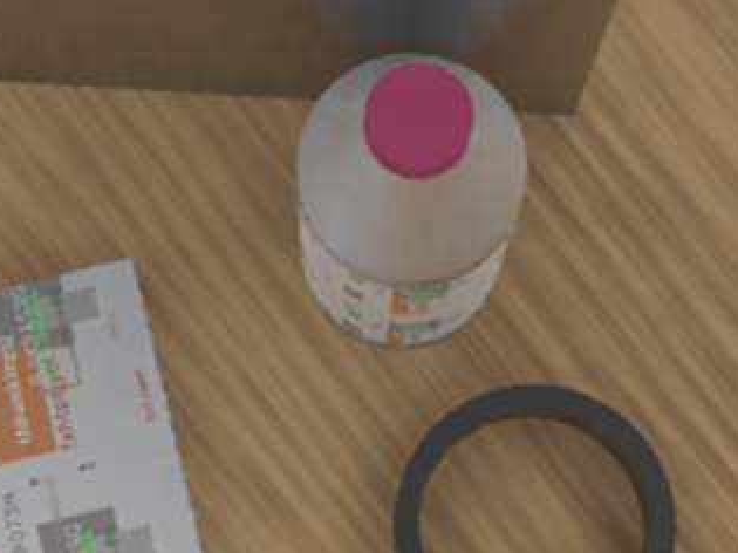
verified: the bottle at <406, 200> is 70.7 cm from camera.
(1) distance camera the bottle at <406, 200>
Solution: 70.7 cm
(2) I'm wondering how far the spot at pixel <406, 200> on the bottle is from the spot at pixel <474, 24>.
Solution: 9.3 cm
